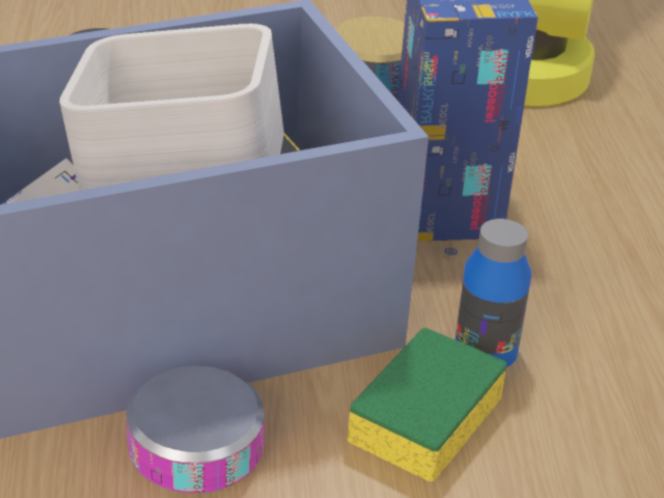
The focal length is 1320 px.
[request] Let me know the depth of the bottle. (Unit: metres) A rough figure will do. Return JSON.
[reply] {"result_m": 0.85}
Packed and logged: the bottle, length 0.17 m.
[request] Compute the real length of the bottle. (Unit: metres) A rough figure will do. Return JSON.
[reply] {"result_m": 0.17}
